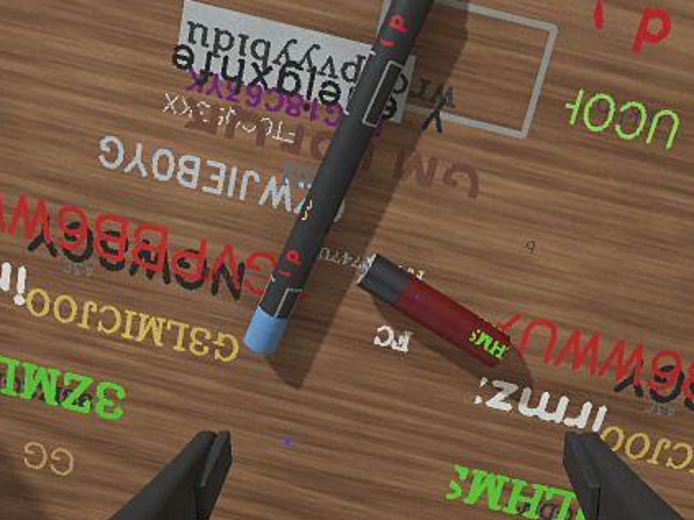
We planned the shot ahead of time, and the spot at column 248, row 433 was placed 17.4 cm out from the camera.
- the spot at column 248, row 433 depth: 17.4 cm.
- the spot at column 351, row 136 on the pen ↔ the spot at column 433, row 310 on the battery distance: 4.4 cm.
